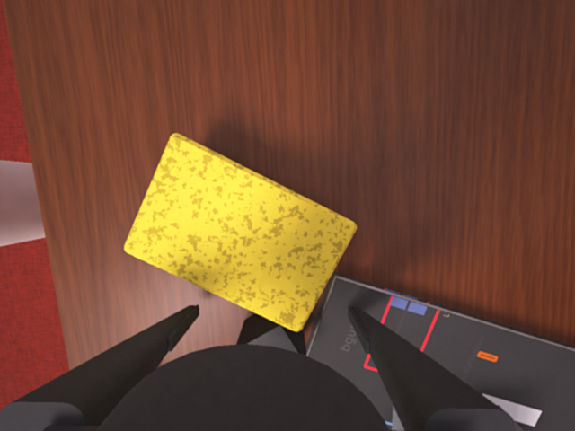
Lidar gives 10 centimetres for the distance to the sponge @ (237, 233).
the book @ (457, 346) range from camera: 13 centimetres
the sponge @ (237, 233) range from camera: 10 centimetres
